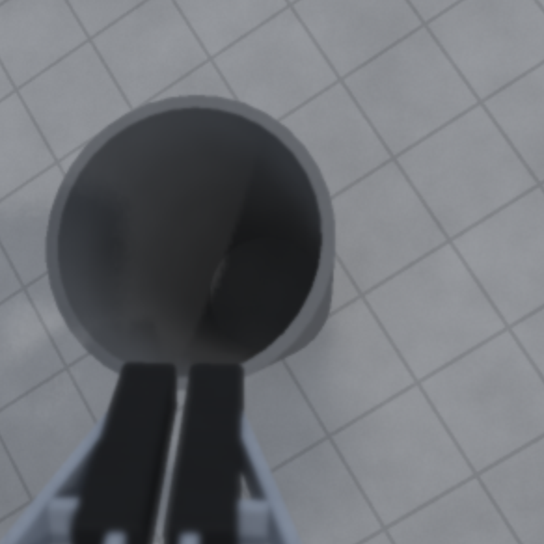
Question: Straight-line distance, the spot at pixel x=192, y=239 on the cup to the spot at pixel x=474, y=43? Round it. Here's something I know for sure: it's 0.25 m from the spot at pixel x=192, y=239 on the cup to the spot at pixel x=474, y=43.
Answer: From what you told me, 0.25 m.

